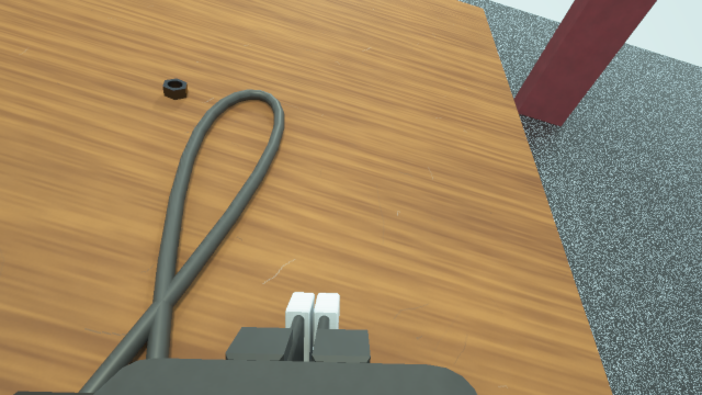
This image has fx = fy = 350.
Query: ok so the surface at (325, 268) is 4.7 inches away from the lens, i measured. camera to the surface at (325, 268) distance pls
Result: 4.7 inches
